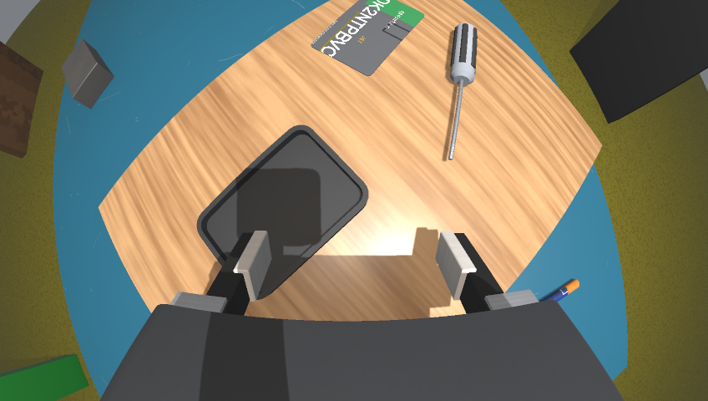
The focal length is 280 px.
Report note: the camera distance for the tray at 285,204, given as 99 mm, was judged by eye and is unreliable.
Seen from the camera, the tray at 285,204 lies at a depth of 162 mm.
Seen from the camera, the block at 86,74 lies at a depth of 154 mm.
